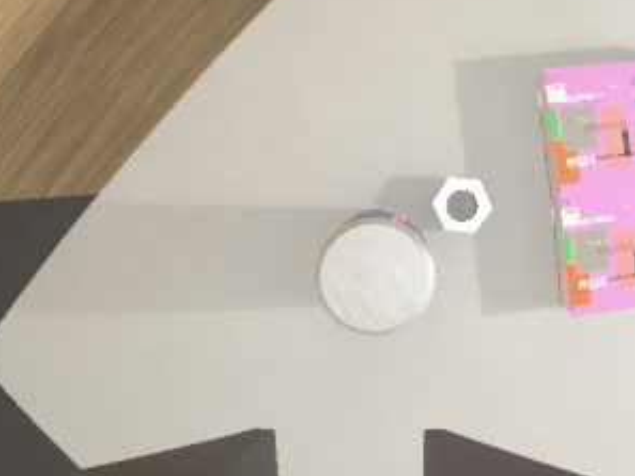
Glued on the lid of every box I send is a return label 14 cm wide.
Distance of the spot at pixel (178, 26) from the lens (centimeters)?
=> 90.2
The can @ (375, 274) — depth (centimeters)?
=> 40
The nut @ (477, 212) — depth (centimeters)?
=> 47.6
